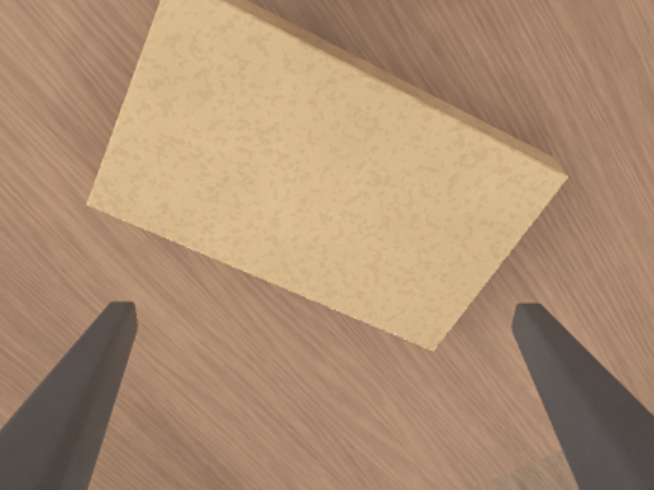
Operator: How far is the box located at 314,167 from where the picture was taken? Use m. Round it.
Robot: 0.24 meters
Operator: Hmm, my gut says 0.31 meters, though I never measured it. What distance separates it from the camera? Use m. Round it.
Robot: 0.24 meters
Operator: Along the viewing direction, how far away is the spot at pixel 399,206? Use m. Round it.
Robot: 0.25 meters
